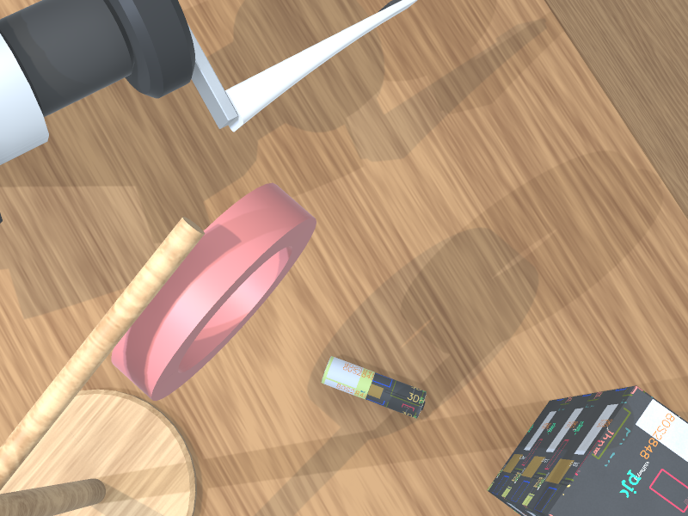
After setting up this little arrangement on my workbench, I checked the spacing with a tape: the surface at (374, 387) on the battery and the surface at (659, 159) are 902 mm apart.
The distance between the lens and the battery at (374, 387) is 657 mm.
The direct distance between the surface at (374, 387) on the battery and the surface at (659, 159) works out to 902 mm.
